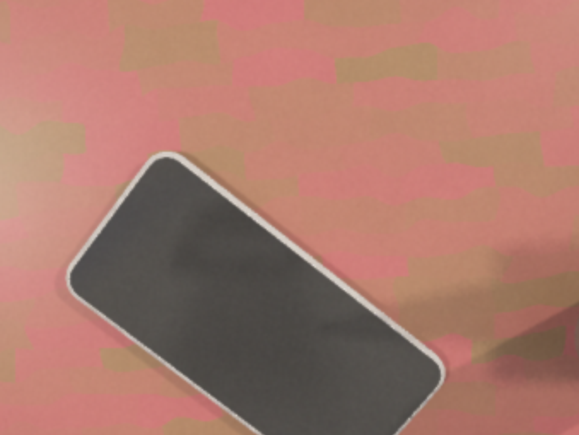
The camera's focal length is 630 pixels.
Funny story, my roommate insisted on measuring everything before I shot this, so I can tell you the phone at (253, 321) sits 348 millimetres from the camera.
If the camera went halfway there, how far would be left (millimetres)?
174 millimetres
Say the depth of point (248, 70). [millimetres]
345 millimetres
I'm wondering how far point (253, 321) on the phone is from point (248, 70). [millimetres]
138 millimetres
